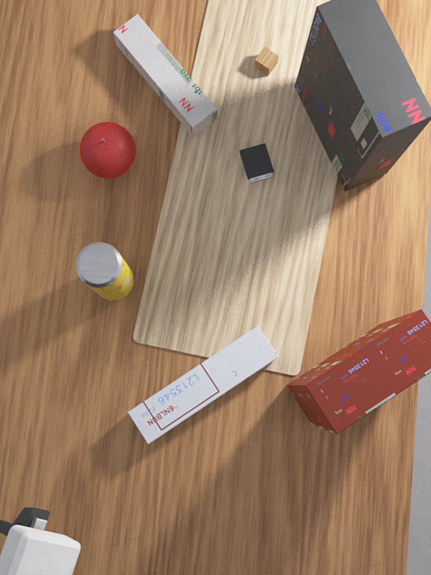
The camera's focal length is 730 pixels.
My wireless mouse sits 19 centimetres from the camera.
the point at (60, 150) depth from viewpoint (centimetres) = 99
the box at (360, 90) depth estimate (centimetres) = 77
